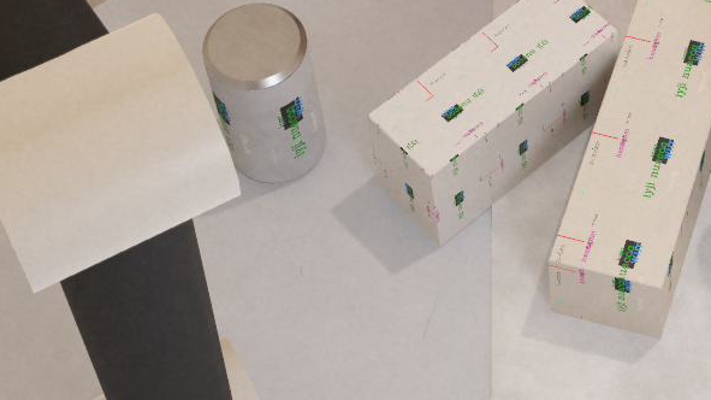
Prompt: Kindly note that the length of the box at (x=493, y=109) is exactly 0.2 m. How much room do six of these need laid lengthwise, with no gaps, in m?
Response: 1.2 m

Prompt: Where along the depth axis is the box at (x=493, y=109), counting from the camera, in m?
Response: 1.6 m

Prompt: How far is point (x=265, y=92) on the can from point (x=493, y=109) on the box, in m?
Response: 0.16 m

